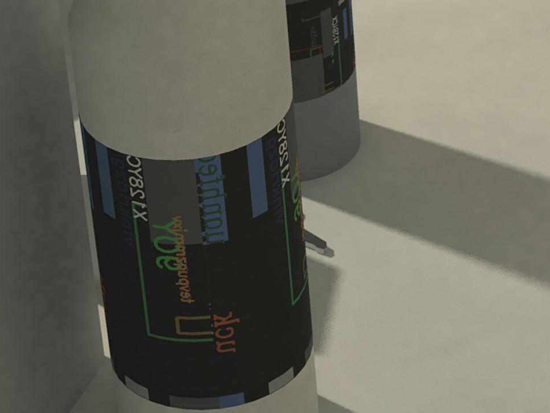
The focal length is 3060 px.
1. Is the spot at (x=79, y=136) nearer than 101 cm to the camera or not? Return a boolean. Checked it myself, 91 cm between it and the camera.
True
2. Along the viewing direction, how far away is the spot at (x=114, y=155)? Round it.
78 cm
